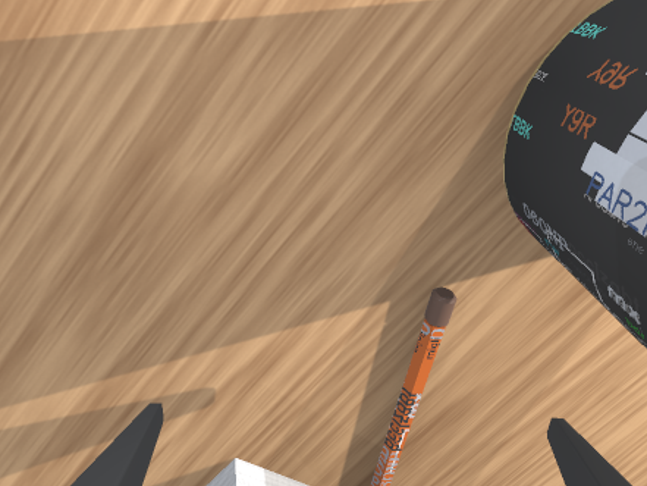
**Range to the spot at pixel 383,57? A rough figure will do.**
It's roughly 4 inches from the lens.

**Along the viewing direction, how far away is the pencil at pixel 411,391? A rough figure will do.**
About 6 inches.

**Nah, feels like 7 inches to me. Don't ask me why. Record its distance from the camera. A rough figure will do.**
Around 6 inches.

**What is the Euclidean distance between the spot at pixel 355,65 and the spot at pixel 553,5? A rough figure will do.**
My estimate is 2 inches.

